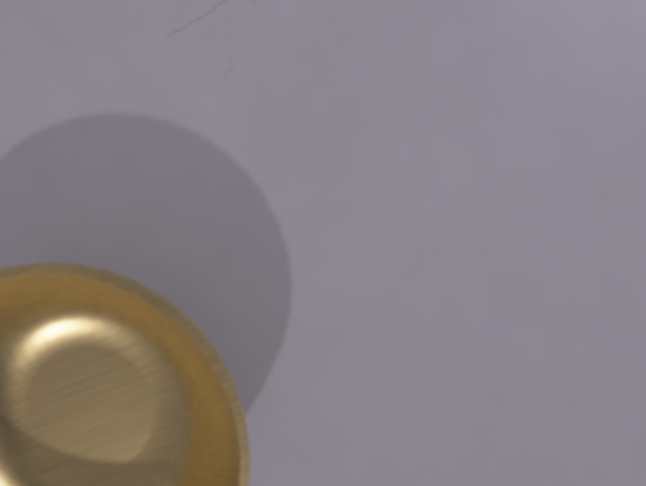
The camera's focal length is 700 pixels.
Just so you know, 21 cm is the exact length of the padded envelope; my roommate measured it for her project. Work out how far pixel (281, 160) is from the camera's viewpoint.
24.7 cm.
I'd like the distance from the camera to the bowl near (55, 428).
25.7 cm.
